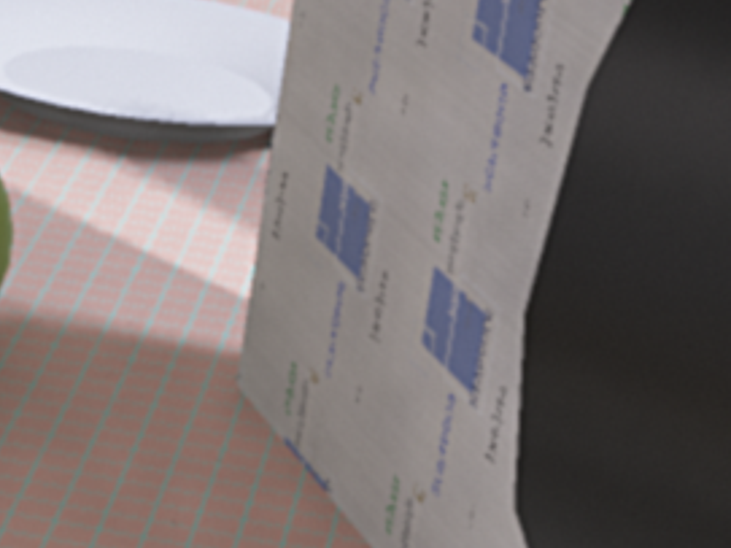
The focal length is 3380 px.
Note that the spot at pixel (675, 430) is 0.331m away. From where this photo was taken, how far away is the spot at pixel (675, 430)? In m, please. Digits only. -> 0.331
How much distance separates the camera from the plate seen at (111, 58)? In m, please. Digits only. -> 1.062
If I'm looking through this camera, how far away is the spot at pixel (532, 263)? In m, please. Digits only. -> 0.658
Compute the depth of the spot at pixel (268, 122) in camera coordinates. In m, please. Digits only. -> 0.977
